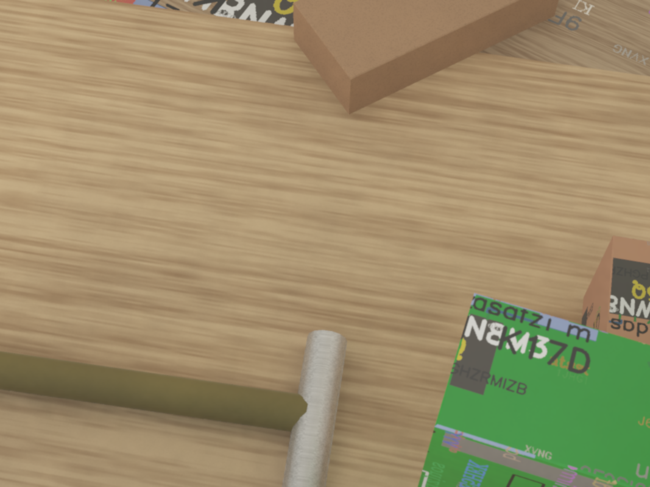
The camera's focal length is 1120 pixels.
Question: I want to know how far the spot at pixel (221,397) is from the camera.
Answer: 71.8cm

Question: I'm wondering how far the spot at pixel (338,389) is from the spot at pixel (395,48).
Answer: 26.5cm

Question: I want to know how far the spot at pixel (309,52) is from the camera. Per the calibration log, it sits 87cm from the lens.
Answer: 87cm

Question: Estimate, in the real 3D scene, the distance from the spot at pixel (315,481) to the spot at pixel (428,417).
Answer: 9.3cm

